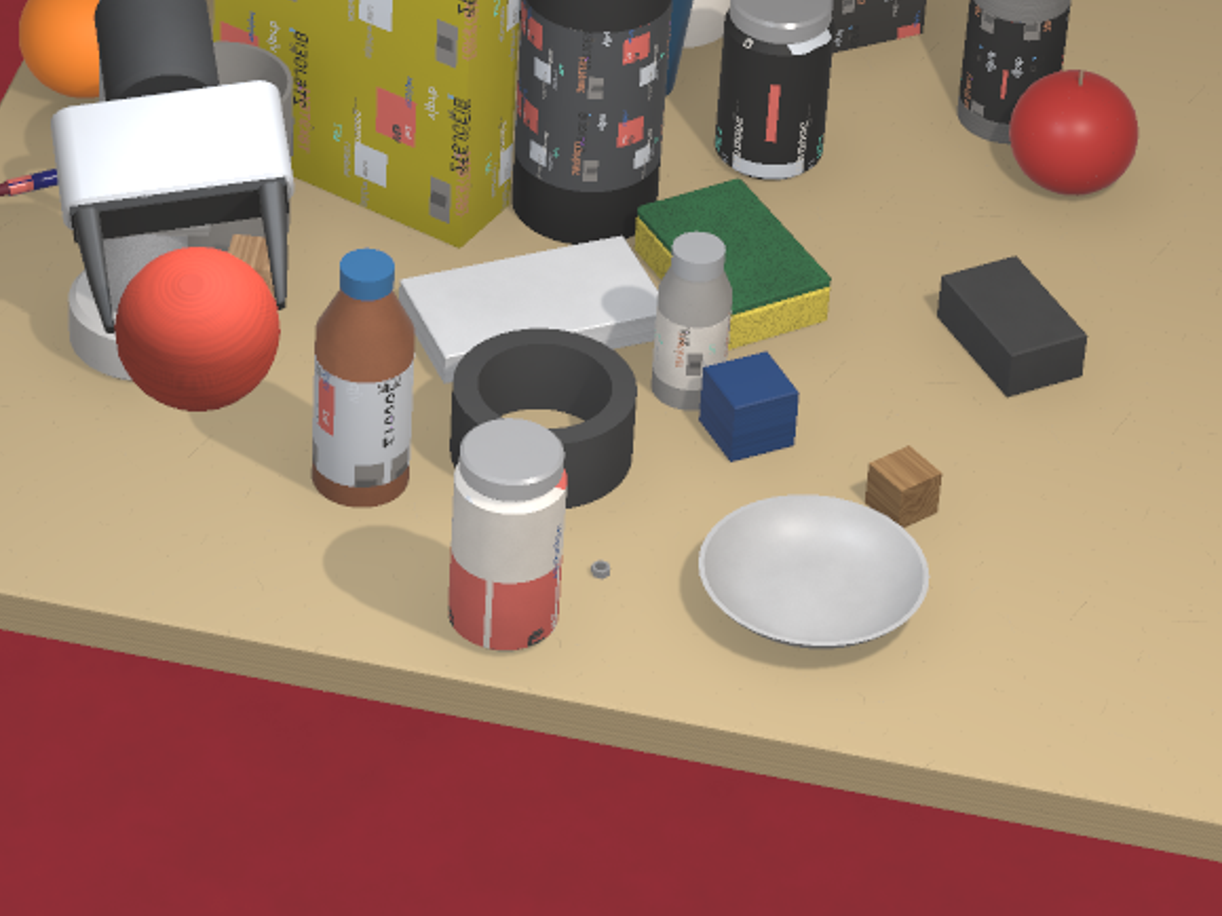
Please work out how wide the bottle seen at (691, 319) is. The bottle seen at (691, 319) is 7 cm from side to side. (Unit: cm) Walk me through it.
Real size ≈ 7.0 cm (from the question)
Answer: 7.0 cm
